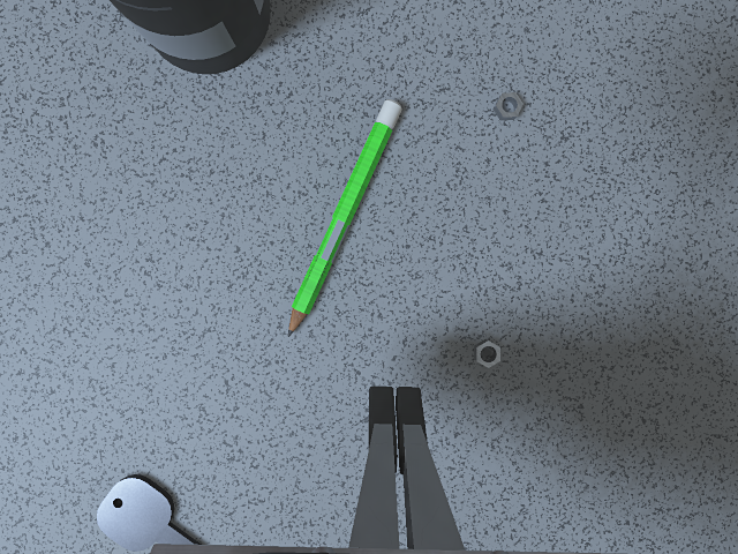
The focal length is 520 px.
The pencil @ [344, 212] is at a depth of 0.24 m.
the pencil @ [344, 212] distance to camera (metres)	0.24
